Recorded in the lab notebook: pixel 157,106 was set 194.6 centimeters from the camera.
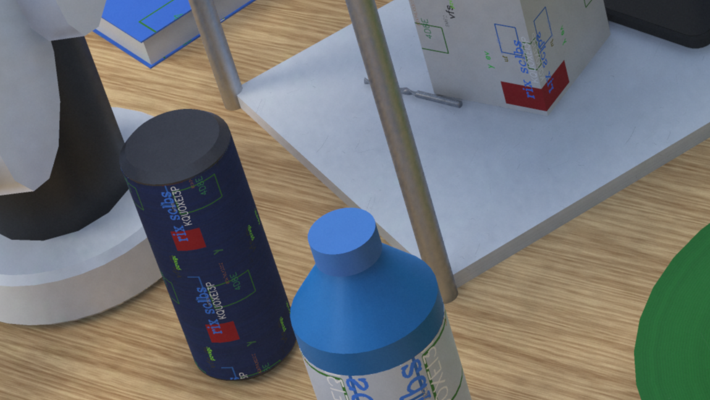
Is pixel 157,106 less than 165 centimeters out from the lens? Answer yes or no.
No
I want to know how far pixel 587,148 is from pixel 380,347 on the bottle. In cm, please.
33.1
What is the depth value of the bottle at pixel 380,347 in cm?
149.7
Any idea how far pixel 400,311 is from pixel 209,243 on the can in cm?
16.6
